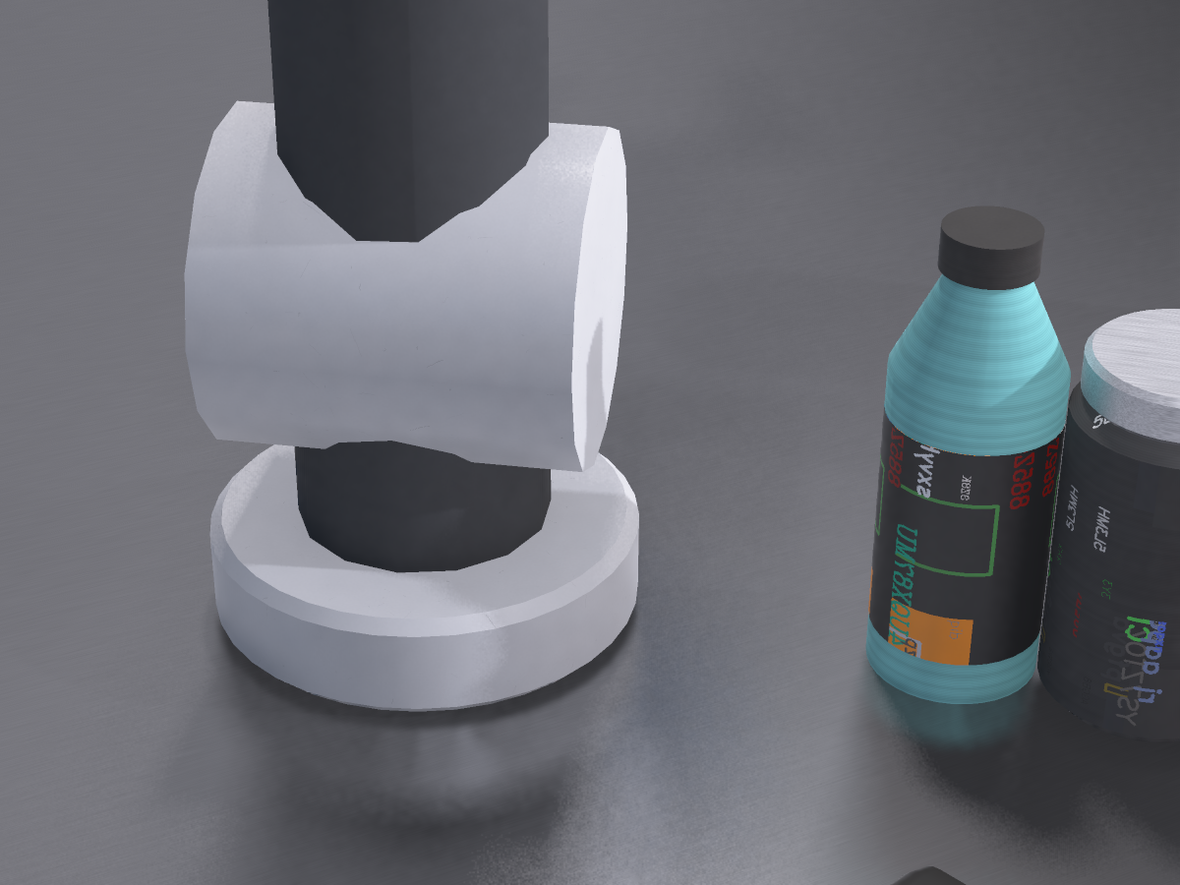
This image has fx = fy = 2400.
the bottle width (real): 53 millimeters
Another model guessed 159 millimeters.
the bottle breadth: 53 millimeters
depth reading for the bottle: 711 millimeters
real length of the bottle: 158 millimeters
